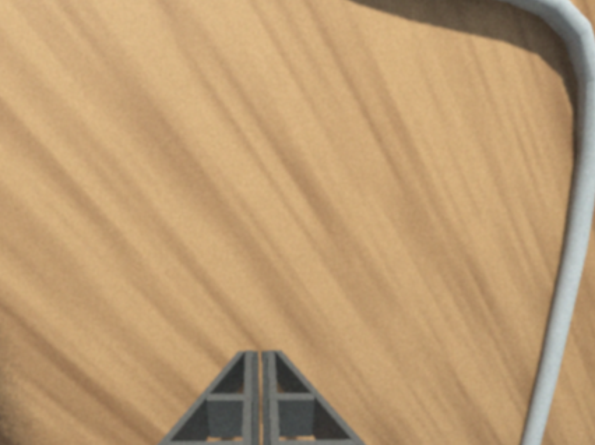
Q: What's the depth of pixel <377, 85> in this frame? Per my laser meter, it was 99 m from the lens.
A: It looks closer to 99 millimetres, so I'd double-check that 99 m.
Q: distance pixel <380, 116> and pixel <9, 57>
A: 70 millimetres
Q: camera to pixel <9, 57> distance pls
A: 74 millimetres
